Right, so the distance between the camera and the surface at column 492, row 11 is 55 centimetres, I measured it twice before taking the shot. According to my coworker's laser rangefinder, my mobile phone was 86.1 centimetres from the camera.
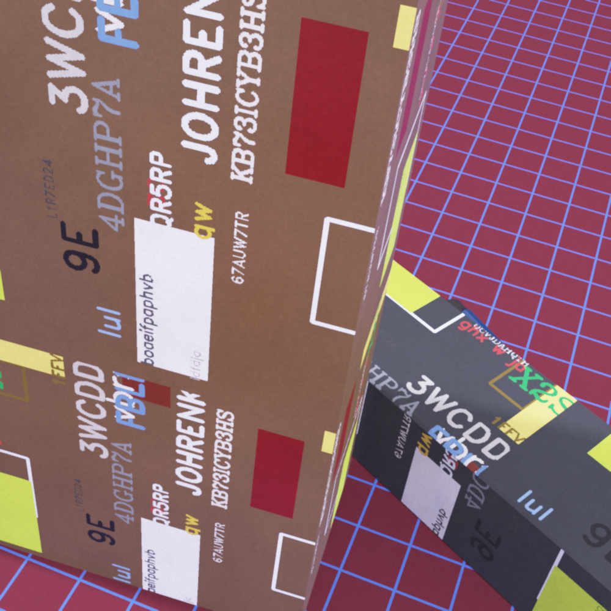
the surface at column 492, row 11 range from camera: 55 centimetres.
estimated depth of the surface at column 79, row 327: 20.3 centimetres.
